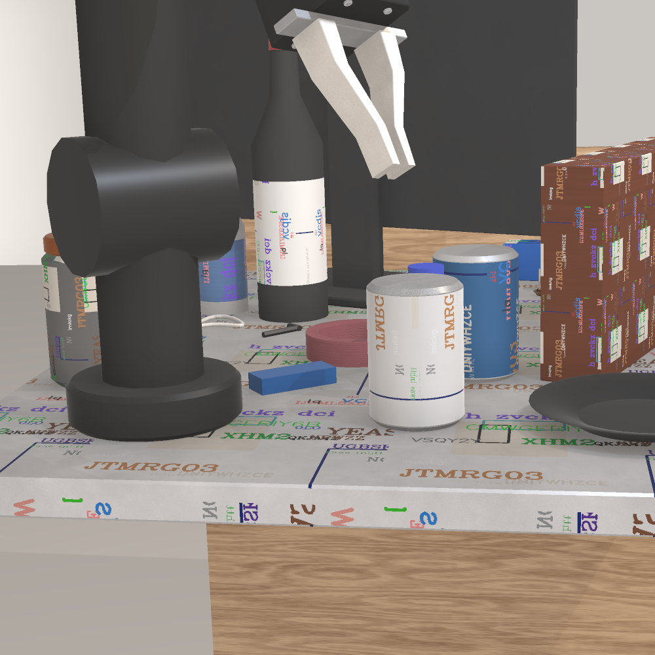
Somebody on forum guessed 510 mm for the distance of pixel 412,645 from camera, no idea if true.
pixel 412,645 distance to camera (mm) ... 1799
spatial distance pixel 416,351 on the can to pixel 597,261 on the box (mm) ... 199
